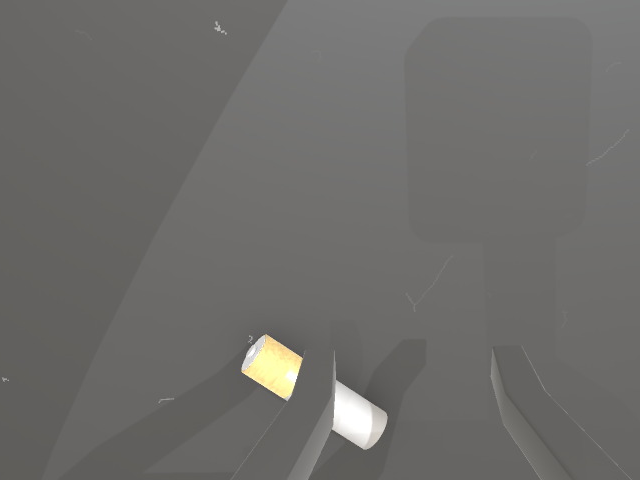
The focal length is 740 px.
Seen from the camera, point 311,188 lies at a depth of 22.4 cm.
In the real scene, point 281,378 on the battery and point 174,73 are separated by 9.8 cm, point to point.
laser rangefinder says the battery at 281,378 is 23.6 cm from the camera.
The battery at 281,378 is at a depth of 23.6 cm.
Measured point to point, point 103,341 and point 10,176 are 6.1 cm apart.
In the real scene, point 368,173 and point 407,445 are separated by 10.2 cm, point to point.
